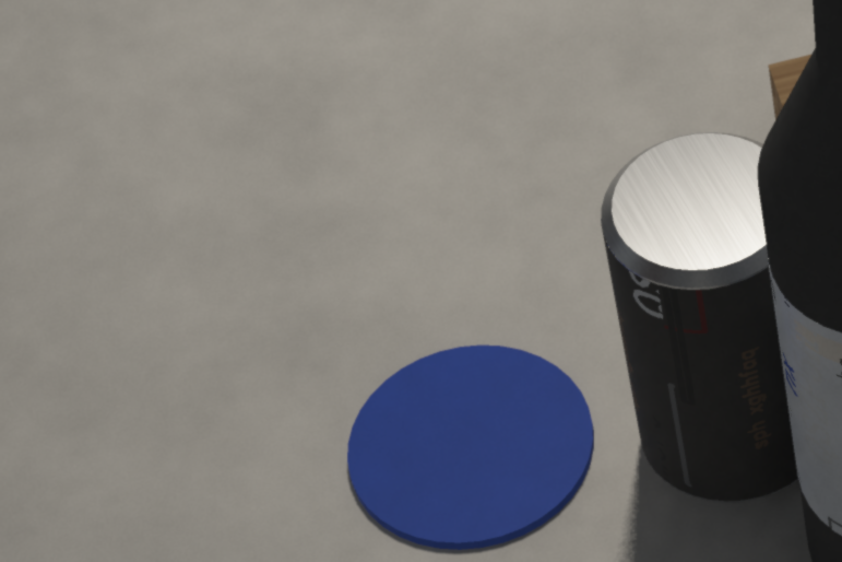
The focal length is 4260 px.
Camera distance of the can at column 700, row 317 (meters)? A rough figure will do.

1.4 meters

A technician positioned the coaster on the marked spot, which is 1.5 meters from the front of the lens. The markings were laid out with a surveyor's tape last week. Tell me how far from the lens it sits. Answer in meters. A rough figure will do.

1.5 meters

